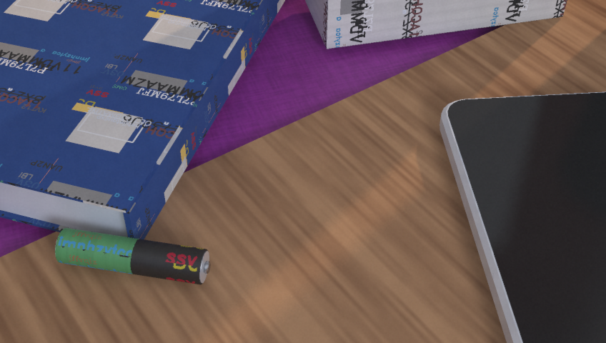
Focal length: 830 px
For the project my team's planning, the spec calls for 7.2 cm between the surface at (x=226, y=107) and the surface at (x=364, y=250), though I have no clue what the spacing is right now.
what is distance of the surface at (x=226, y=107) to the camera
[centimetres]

approximately 30.7 cm

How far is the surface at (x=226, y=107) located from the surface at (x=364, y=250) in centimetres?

approximately 8.5 cm

